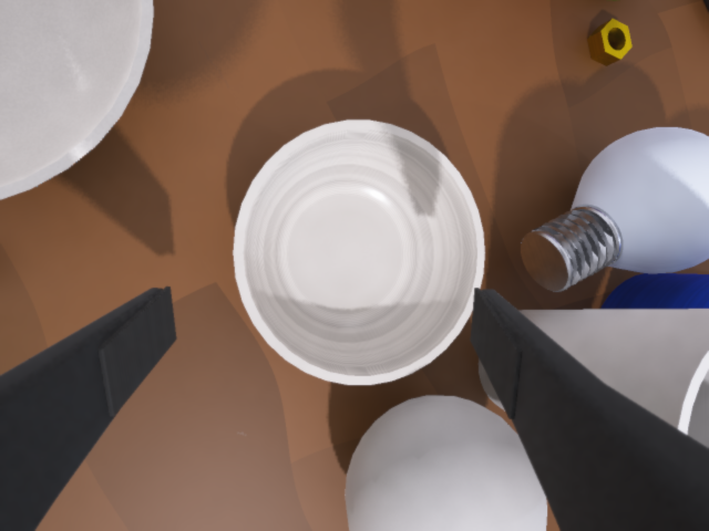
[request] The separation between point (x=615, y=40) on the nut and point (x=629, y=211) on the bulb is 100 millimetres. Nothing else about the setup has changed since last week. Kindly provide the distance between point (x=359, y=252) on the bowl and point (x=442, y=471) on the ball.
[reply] 83 millimetres
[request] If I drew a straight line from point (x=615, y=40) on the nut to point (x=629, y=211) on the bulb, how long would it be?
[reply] 100 millimetres
